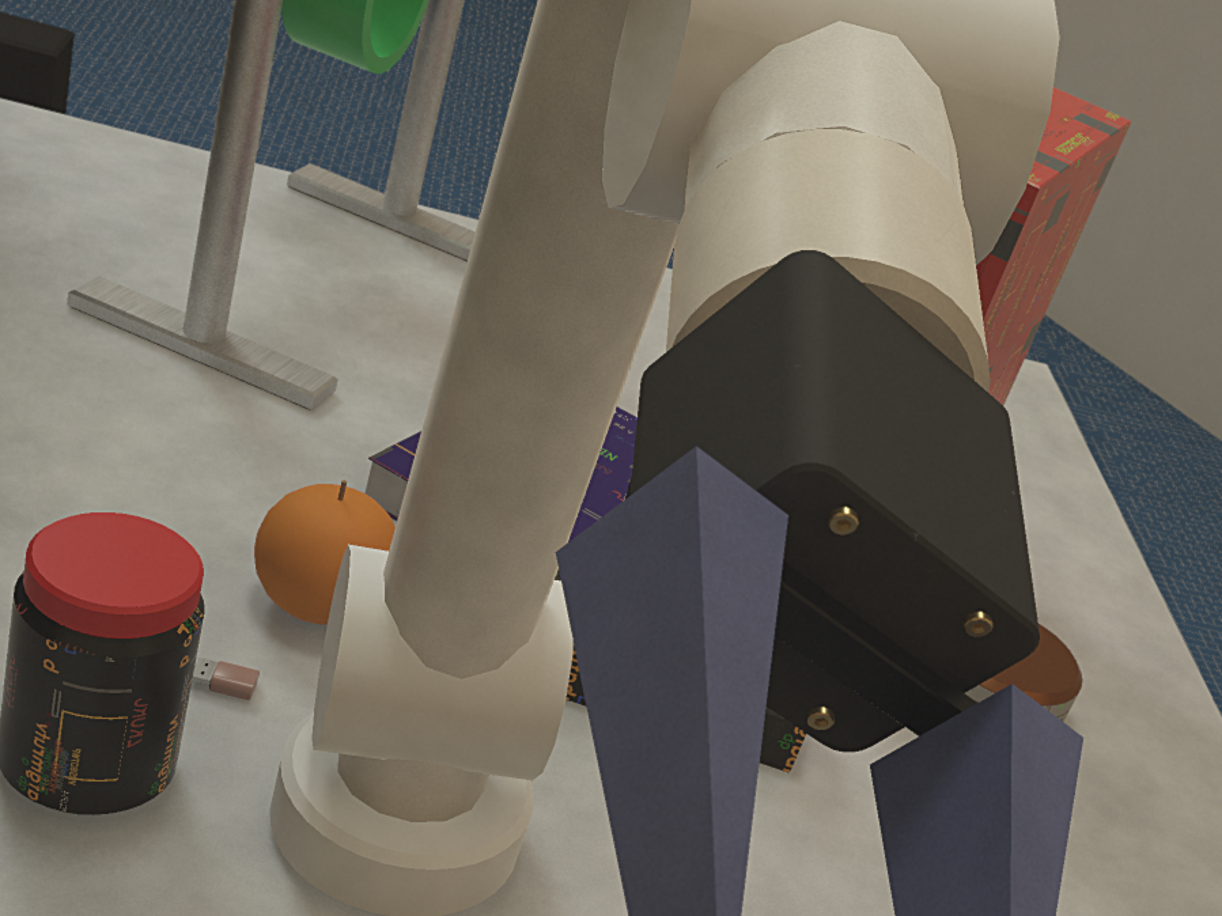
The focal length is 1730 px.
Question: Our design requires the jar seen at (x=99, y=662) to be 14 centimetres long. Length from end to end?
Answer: The true length of the jar seen at (x=99, y=662), not its pixel size, is 12 centimetres.

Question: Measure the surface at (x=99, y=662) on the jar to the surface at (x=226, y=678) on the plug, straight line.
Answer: The straight-line distance between the surface at (x=99, y=662) on the jar and the surface at (x=226, y=678) on the plug is 13 centimetres.

